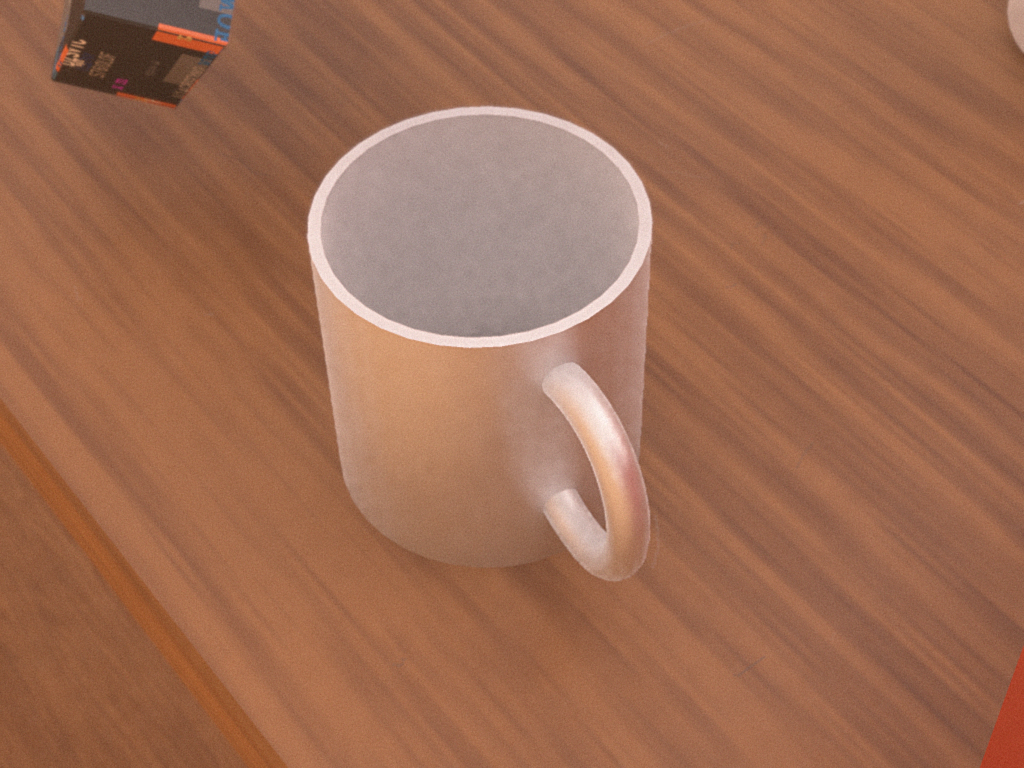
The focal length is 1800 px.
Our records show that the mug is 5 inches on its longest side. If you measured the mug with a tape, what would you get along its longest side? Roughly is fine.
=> 5 inches
